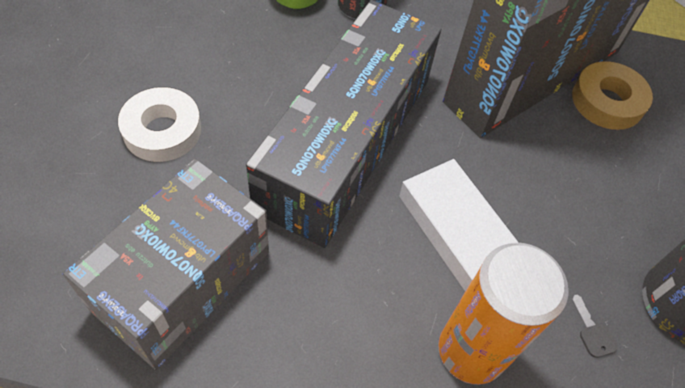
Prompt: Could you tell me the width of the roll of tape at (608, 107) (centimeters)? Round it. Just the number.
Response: 7

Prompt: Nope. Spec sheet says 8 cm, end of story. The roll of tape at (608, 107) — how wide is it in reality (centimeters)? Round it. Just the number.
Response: 8

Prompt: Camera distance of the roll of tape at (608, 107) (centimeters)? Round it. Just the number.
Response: 69

